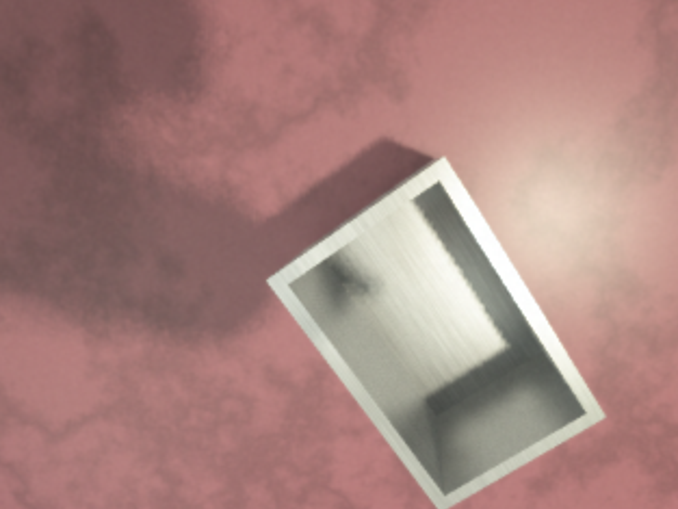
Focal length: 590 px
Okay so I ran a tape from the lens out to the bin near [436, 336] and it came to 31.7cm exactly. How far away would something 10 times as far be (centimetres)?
317 cm

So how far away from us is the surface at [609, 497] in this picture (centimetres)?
~32.1 cm

